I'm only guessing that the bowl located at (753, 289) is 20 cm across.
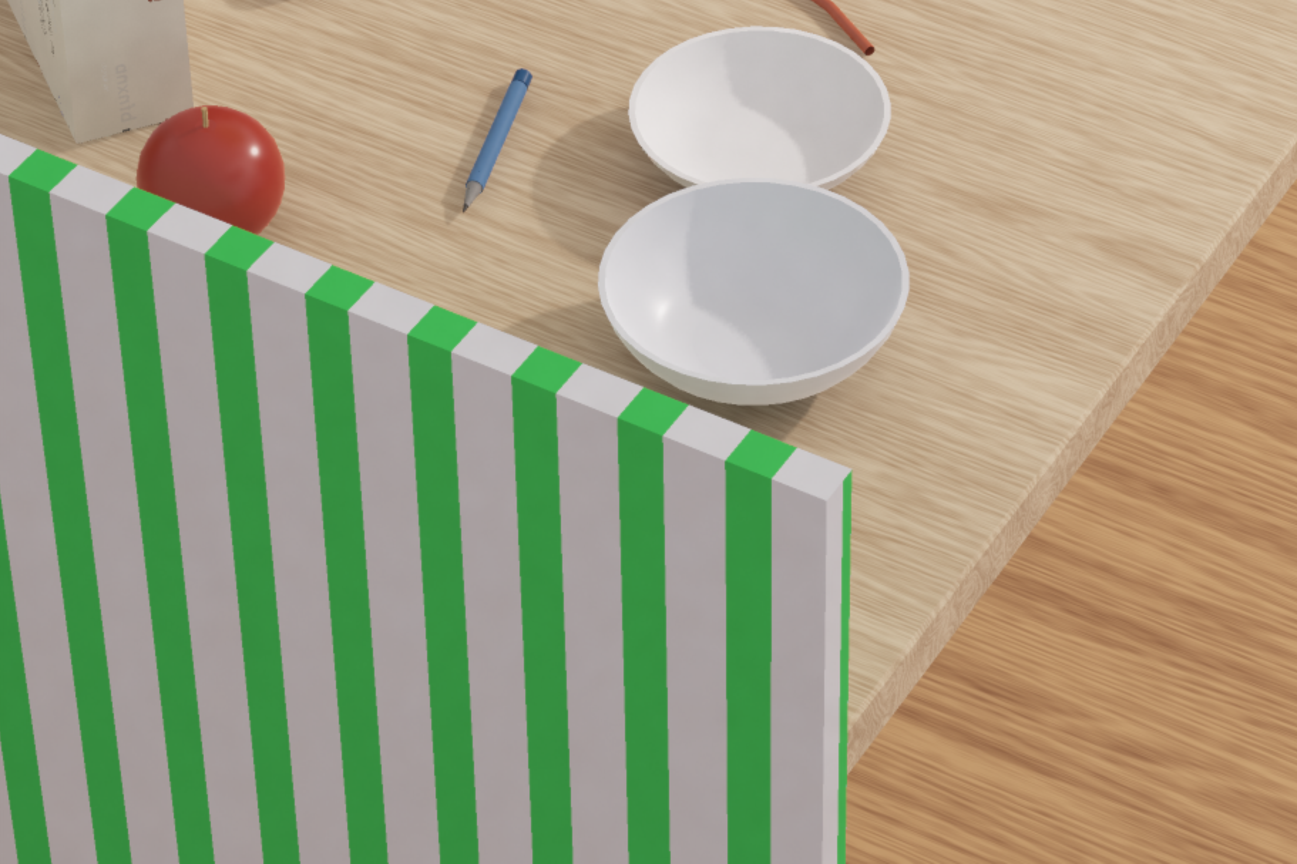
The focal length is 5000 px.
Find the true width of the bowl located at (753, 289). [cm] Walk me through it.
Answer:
Distance ~ 219.9 cm
Endpoints: (600, 291), (907, 291)
Span in the image = 907 - 600 = 307 px
Physical span = distance * span in the image / focal length = 219.9 * 307 / 5000 = 13.5 cm
